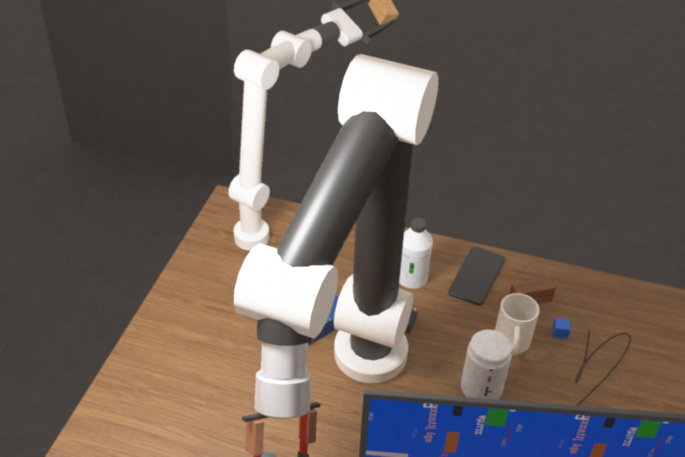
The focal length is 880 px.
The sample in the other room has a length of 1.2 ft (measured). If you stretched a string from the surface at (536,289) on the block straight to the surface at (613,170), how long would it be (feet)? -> ~5.5 ft
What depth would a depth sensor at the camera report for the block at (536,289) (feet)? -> ~5.9 ft
